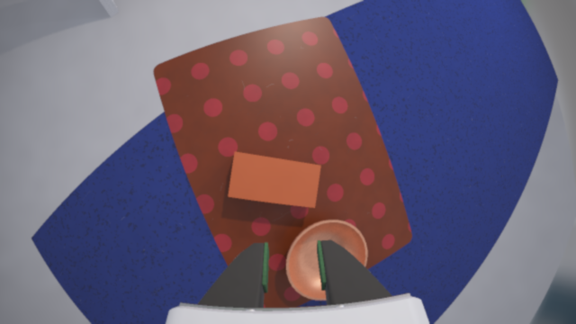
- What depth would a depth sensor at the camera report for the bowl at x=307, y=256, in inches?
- Looks like 12.4 inches.
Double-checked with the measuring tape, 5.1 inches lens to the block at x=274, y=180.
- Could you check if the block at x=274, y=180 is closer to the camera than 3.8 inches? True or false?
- false
